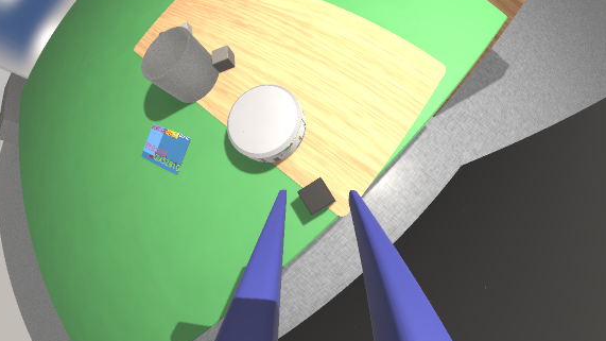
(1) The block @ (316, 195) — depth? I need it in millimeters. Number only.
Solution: 237
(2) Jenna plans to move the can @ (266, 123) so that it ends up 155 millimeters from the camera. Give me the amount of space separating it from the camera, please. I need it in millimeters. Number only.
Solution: 249
